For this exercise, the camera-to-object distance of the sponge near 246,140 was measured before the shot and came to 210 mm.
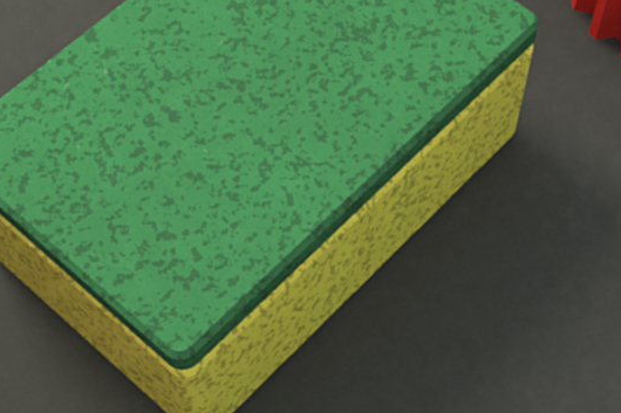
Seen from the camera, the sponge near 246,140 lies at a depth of 210 mm.
